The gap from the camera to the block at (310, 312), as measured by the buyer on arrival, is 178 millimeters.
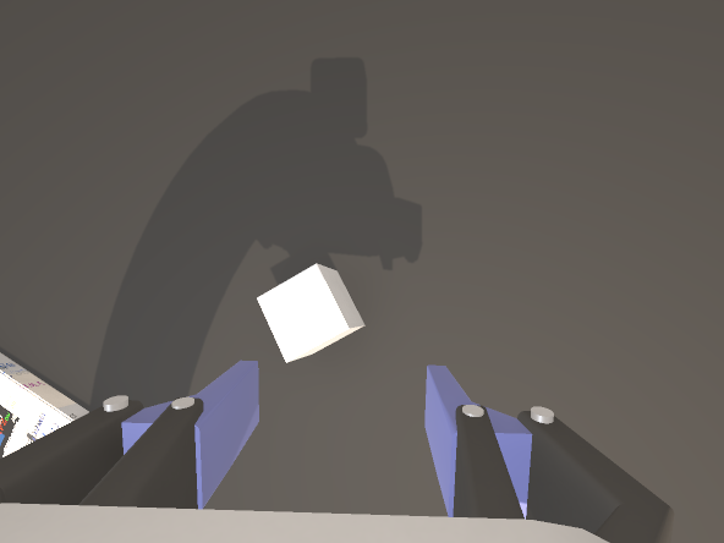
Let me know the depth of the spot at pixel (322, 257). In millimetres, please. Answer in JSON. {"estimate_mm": 219}
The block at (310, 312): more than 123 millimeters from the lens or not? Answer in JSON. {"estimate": true}
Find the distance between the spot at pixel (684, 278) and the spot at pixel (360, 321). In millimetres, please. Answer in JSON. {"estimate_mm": 167}
